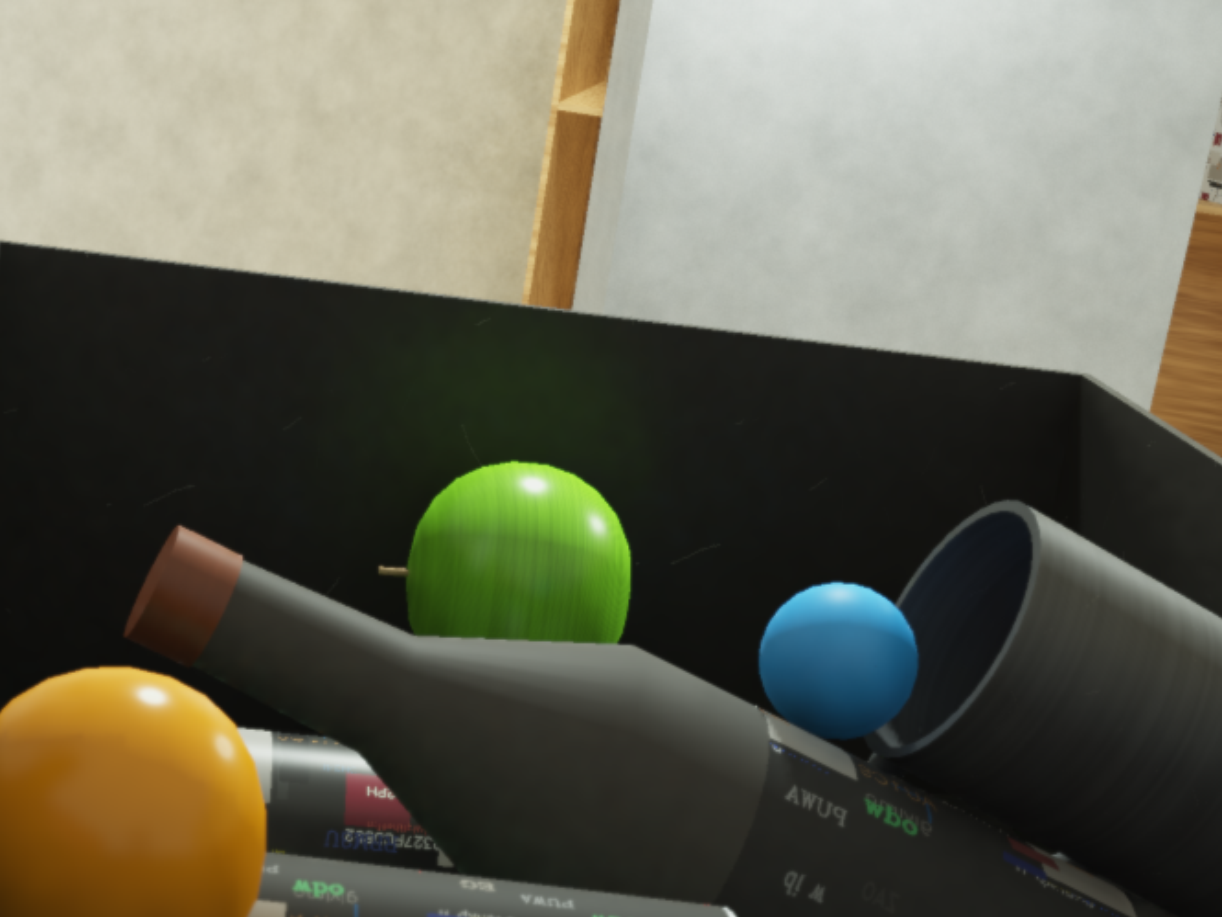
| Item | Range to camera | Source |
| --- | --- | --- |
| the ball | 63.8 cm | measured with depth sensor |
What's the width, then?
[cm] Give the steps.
Distance from the camera ~ 63.8 cm (your figure)
Edge pixels: (759, 661), (917, 661)
Size in the image = 917 - 759 = 158 px
Focal length ~ 2550 px
True size = distance from the camera * size in the image / focal length = 63.8 * 158 / 2550 = 4.0 cm
